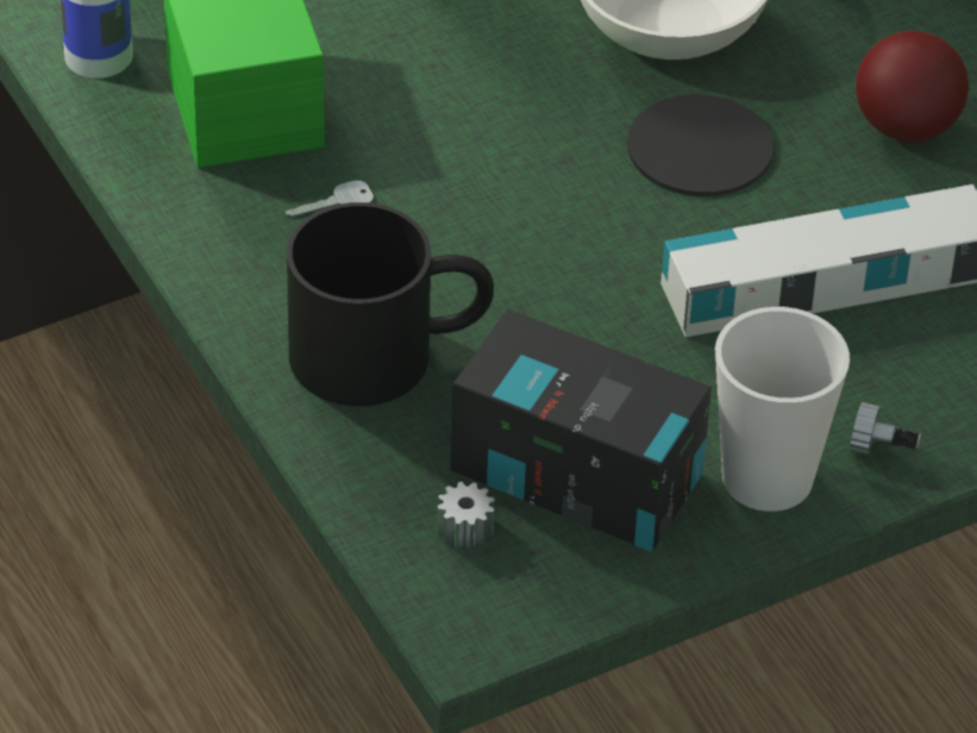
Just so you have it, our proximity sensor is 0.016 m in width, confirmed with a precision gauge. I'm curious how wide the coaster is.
Around 0.09 m, I'd say.

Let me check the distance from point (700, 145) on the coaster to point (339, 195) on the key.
It comes to 0.22 m.

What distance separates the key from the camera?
2.15 m from the camera.

